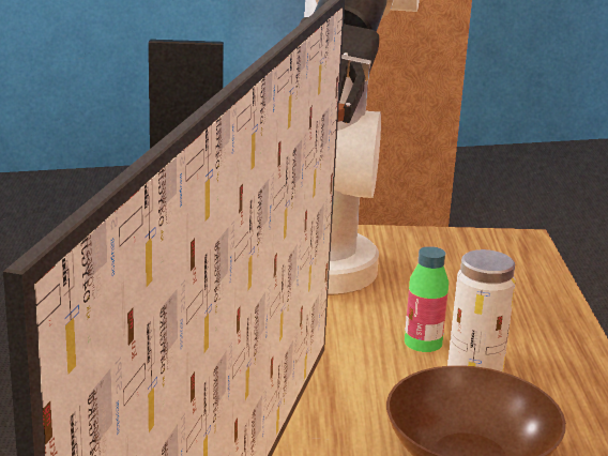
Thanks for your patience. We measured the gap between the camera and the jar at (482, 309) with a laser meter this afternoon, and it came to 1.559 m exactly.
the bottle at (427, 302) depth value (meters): 1.688
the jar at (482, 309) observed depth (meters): 1.559
